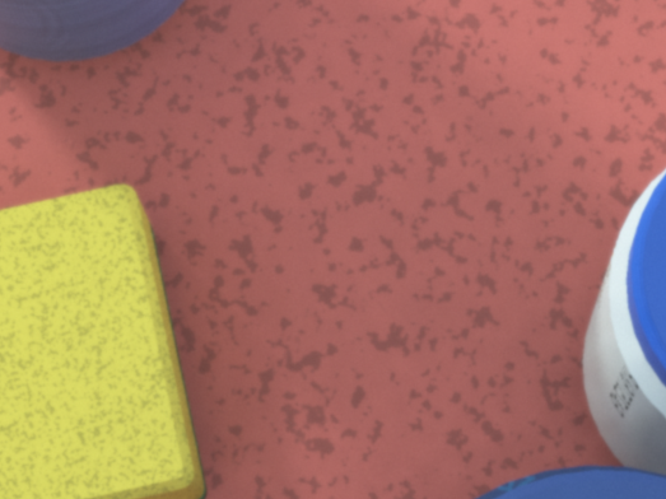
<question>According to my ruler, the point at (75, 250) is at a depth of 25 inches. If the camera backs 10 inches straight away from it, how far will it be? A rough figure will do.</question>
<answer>That would be 35 inches.</answer>
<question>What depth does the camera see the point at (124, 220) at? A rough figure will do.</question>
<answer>It's 25 inches away.</answer>
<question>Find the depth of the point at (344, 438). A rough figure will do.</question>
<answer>It's 26 inches away.</answer>
